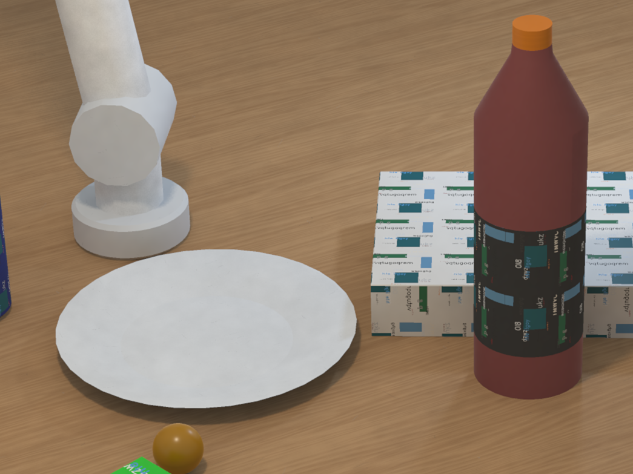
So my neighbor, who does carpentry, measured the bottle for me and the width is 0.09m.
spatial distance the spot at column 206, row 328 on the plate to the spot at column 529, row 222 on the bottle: 0.34m
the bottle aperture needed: 0.09m
